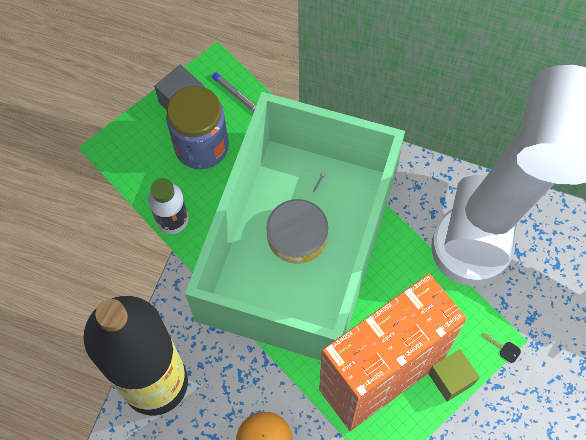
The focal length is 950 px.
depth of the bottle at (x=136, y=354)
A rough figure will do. The bottle at (x=136, y=354) has a depth from the camera of 101 cm.
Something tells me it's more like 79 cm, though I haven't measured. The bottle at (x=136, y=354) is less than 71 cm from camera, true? No
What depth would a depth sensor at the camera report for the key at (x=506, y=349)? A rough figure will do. The z-distance from the camera to the key at (x=506, y=349) is 126 cm.
